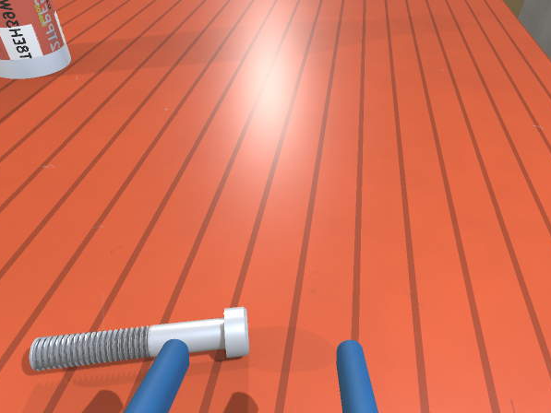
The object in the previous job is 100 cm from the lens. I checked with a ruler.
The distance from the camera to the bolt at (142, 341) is 15.6 cm.
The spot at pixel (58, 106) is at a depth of 30.5 cm.
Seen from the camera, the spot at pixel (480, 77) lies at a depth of 35.9 cm.
